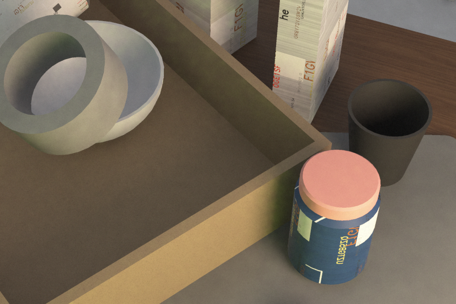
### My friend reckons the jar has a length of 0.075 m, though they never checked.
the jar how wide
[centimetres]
approx. 6.4 cm

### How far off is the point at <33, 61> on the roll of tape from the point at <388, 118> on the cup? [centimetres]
approx. 31.9 cm

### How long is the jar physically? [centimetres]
approx. 11.3 cm

